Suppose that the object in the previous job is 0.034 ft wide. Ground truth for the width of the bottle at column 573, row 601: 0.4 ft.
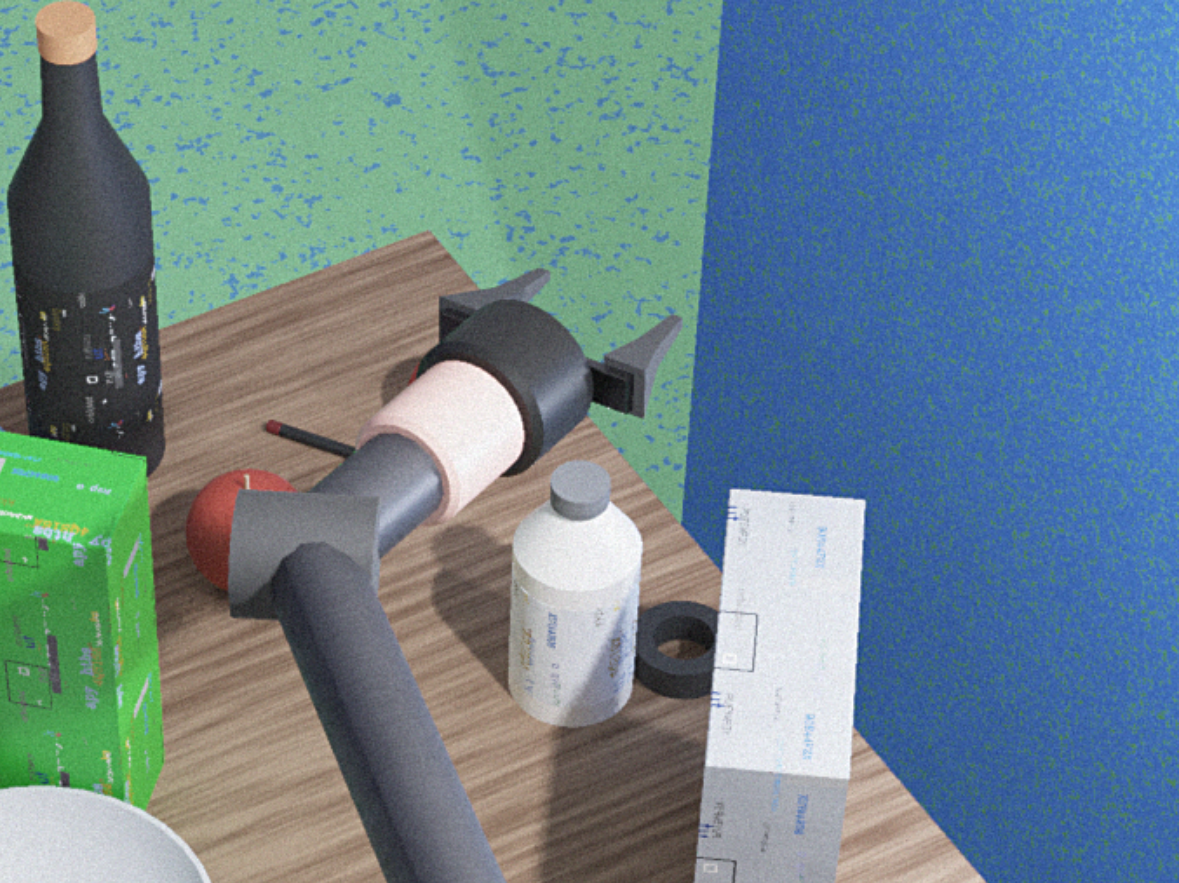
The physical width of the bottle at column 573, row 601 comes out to 0.4 ft.
